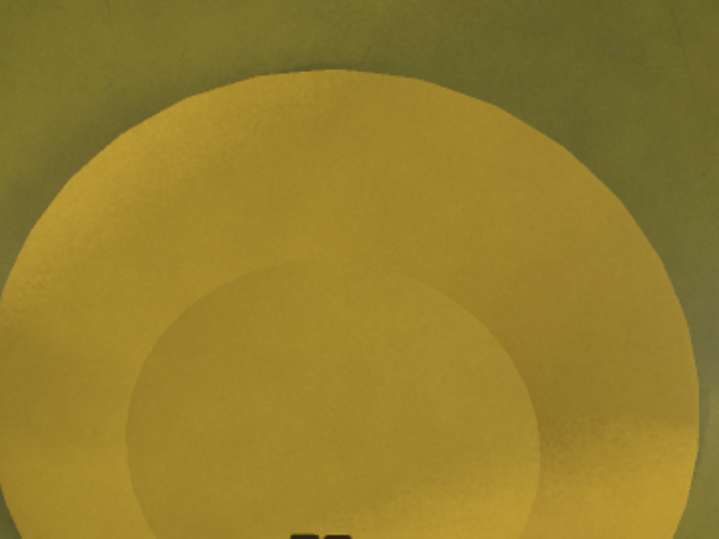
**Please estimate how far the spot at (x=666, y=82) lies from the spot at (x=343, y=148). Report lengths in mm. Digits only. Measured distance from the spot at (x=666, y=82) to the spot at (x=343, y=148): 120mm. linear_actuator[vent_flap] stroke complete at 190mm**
120

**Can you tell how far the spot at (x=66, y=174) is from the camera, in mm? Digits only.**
175

